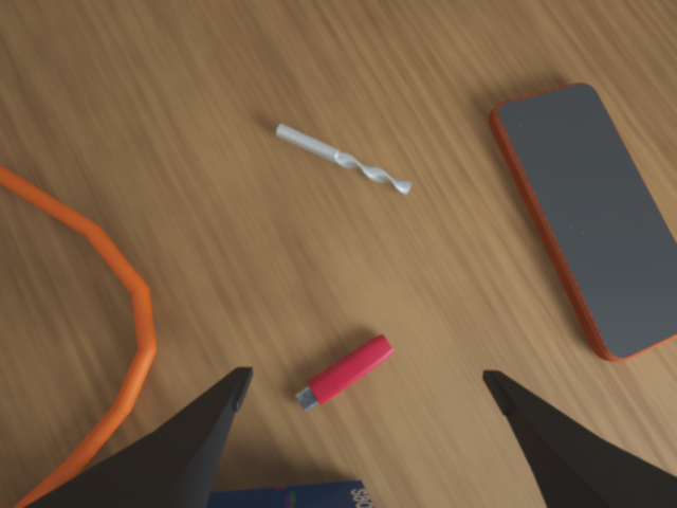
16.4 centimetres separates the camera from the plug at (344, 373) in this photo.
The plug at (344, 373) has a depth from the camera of 16.4 centimetres.
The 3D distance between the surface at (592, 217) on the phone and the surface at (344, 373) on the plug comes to 16.7 centimetres.
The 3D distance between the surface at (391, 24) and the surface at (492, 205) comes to 13.2 centimetres.
